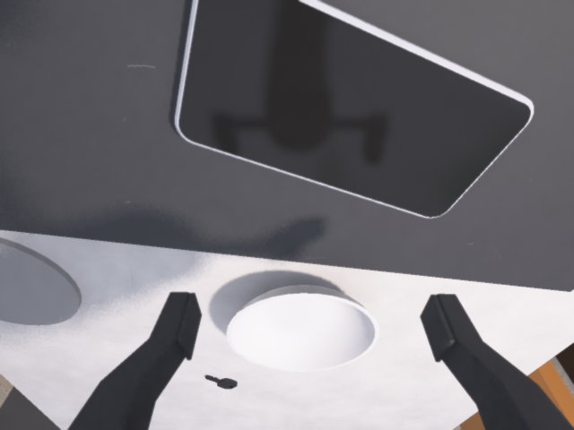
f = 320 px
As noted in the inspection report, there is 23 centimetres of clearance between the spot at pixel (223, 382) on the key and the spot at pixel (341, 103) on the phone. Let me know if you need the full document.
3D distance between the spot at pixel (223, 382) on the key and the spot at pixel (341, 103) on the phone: 23 centimetres
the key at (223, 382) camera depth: 24.6 centimetres
